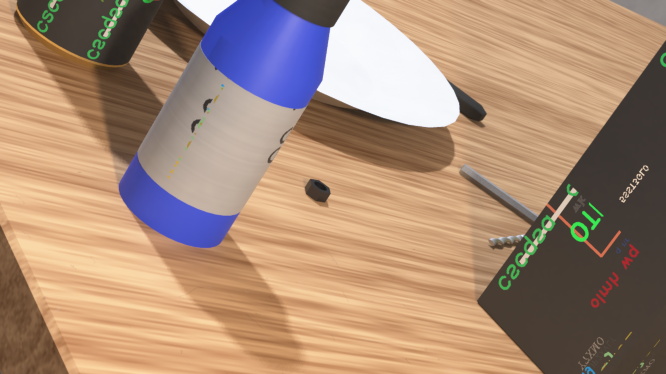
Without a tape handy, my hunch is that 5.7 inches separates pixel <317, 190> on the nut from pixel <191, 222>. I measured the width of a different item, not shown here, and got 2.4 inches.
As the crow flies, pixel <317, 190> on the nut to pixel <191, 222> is 4.3 inches.
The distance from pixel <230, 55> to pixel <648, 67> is 7.1 inches.
